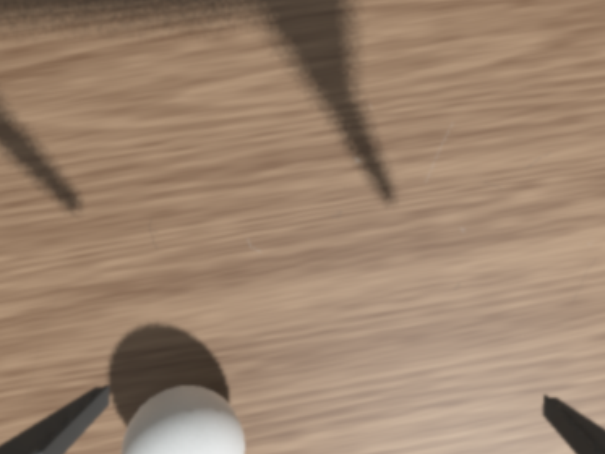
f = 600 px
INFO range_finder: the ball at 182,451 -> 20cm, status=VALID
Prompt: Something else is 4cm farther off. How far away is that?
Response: Going by the figure you gave, it's 24cm.

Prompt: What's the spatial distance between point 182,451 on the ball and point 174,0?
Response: I get 16.3cm.

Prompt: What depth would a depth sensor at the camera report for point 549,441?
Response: The camera is 24.5cm from point 549,441.

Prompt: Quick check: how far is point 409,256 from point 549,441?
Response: Straight line: 9.3cm.

